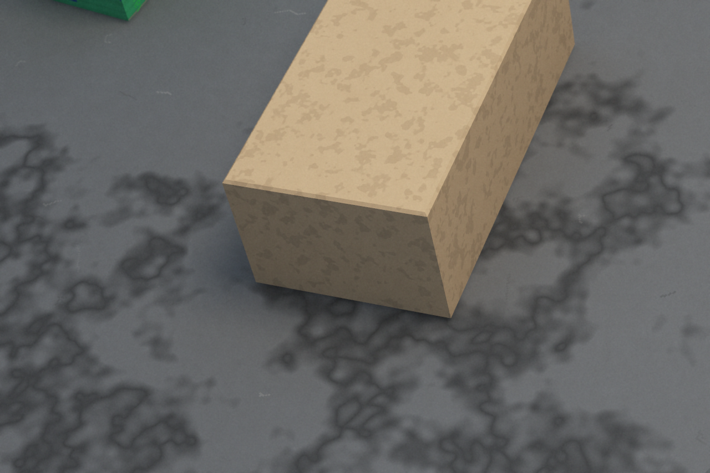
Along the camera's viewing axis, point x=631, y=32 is 58 cm out.
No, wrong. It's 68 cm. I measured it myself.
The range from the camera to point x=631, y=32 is 68 cm.
